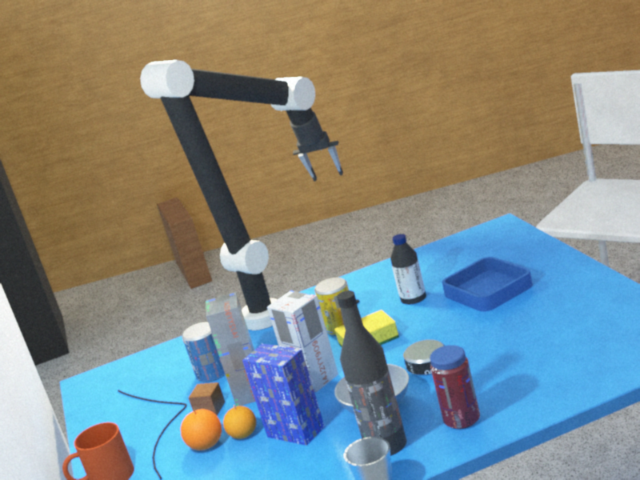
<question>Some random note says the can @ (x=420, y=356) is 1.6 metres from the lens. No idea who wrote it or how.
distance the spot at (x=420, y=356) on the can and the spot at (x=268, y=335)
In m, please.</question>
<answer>about 0.45 metres</answer>
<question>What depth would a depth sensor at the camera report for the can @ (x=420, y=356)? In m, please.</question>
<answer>about 1.88 metres</answer>
